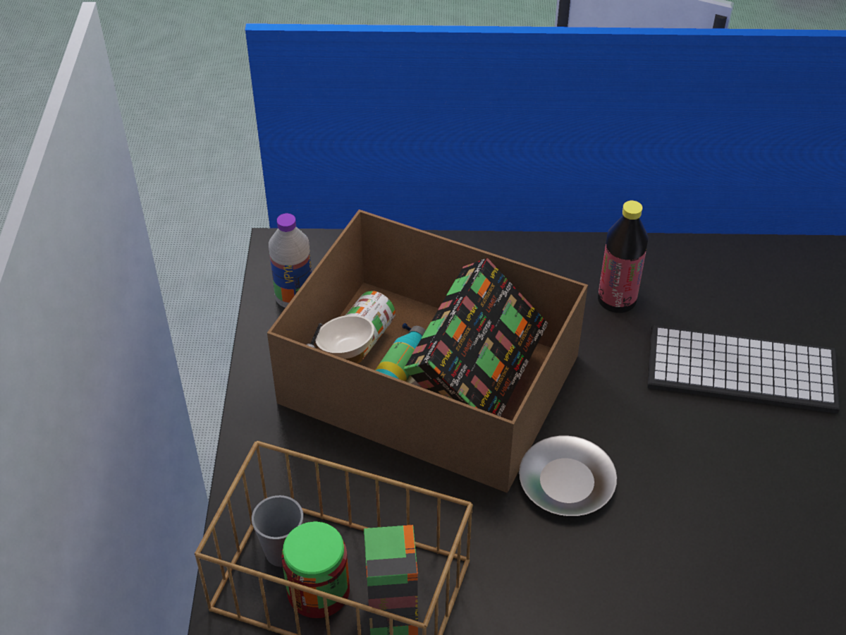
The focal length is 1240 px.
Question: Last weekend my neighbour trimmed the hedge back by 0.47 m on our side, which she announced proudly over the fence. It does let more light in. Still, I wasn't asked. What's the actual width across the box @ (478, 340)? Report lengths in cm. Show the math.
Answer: Depth ≈ 191.2 cm
Endpoints: (436, 312), (526, 364)
Size in the image = √((526 - 436)² + (364 - 312)²) = 104 px
True size = depth × size in the image / focal length = 191.2 × 104 / 1240 = 16.0 cm
